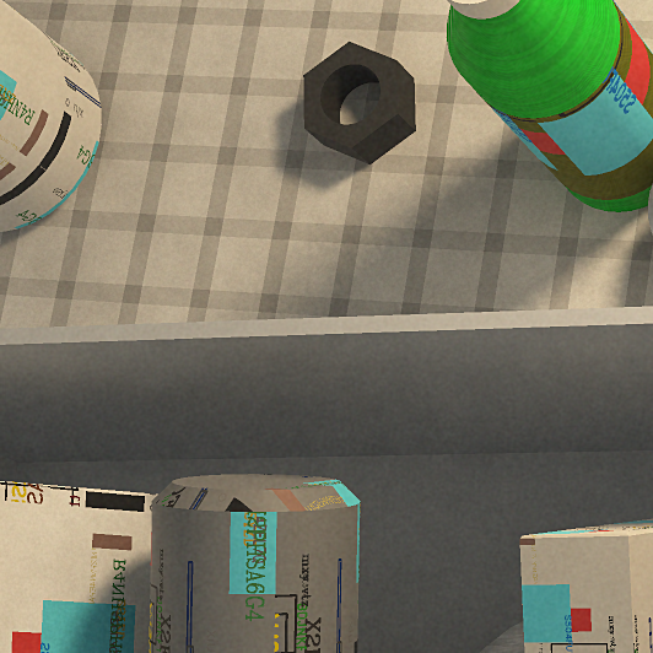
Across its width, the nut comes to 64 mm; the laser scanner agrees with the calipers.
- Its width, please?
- The answer is 64 mm.
